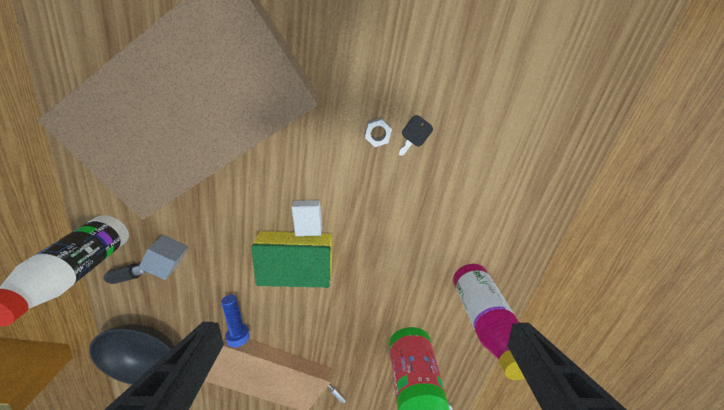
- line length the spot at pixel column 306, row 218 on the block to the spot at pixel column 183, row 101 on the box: 0.167 m
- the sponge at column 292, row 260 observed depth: 0.362 m
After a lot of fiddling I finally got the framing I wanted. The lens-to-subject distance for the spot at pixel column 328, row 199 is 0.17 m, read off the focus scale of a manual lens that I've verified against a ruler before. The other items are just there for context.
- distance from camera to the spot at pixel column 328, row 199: 0.17 m
